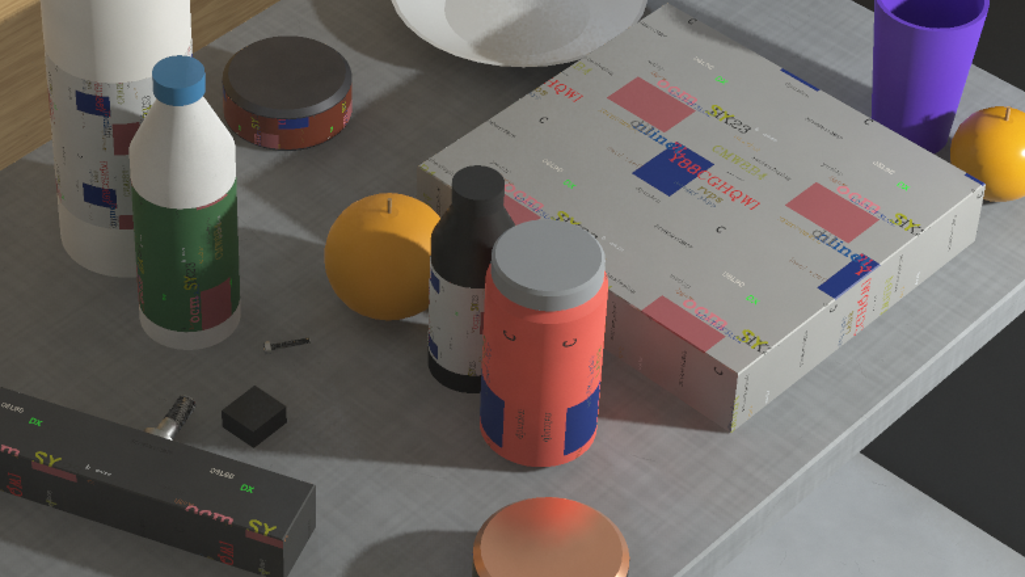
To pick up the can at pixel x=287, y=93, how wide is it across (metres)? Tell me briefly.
0.08 meters or so.
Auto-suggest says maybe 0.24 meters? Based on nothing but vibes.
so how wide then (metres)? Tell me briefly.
Just about 0.08 meters.
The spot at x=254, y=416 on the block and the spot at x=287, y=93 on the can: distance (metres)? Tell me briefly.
Roughly 0.27 meters.
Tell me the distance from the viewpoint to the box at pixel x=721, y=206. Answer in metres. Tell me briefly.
Depth: 1.75 meters.
